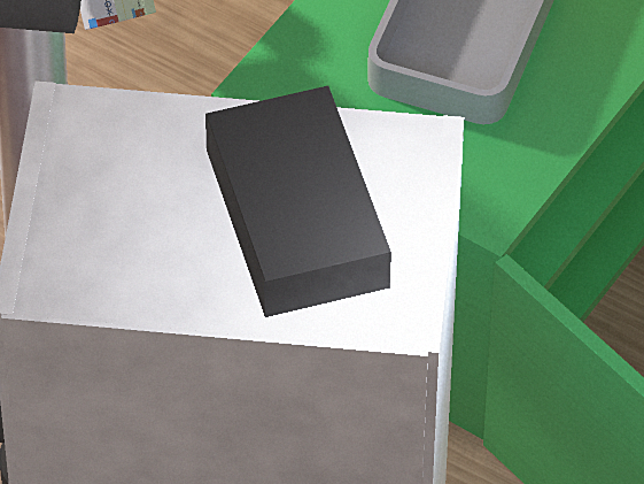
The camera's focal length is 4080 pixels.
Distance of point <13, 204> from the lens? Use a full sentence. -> The camera sees point <13, 204> at a depth of 2.95 meters.
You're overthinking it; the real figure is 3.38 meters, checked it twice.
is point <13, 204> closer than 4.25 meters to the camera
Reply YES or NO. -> YES
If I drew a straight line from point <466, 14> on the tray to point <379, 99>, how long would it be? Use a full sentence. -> As the crow flies, point <466, 14> on the tray to point <379, 99> is 0.14 meters.
